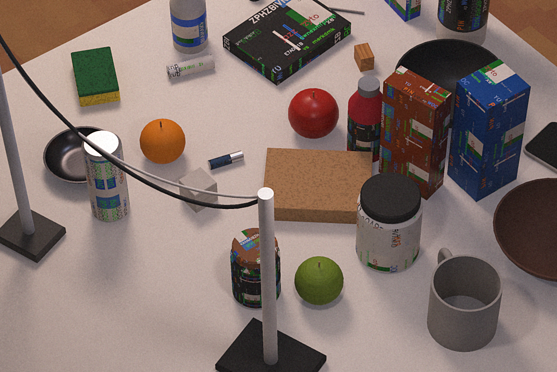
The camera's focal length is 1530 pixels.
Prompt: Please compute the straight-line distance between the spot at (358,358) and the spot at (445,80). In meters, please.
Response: 0.51 metres.

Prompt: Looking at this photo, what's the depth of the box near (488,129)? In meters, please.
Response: 2.01 metres.

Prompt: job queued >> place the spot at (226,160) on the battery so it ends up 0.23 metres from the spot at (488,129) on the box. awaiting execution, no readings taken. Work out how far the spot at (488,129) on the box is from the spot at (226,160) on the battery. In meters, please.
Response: 0.38 metres.

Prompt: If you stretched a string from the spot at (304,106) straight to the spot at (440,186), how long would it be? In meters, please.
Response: 0.22 metres.

